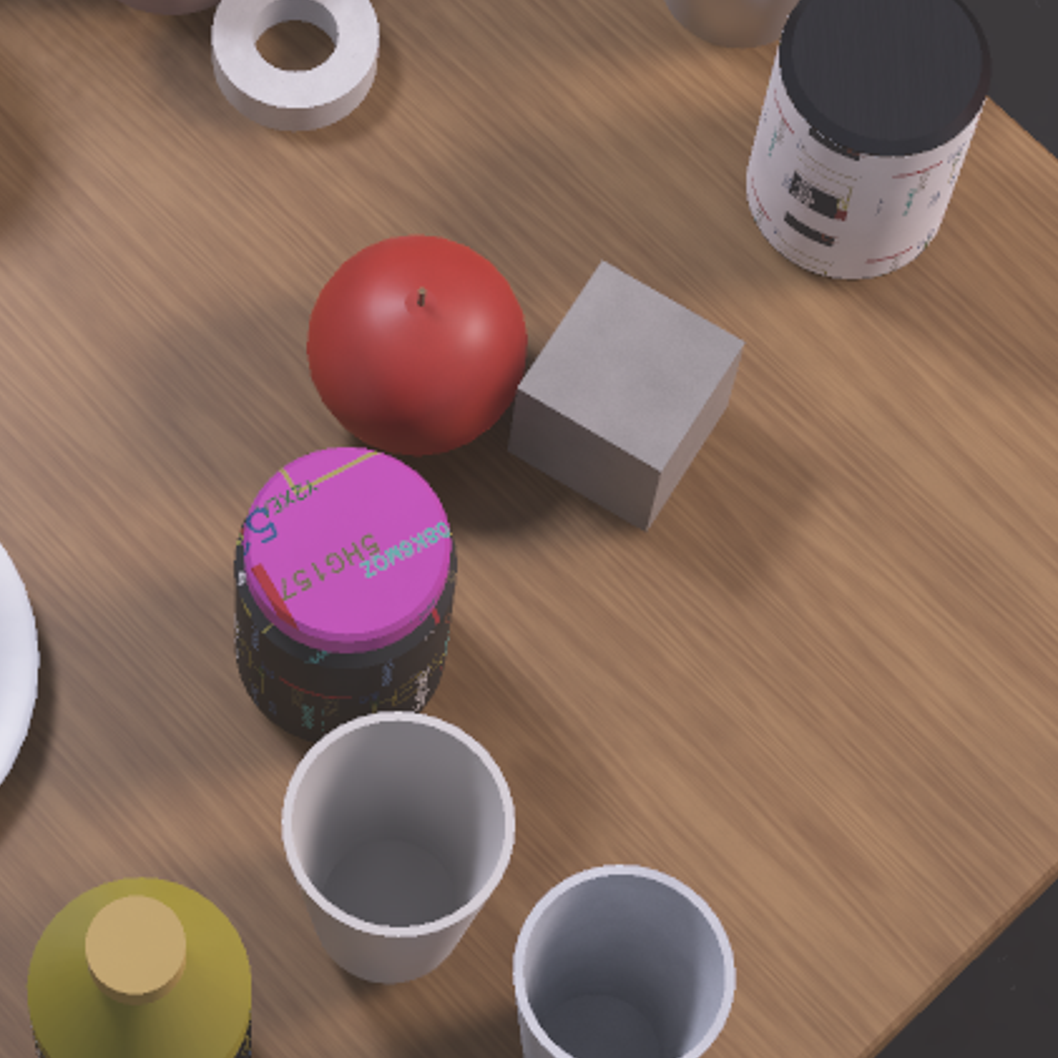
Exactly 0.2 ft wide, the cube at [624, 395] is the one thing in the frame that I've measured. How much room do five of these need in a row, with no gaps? That comes to 1 ft.
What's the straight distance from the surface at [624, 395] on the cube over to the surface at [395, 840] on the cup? 0.5 ft
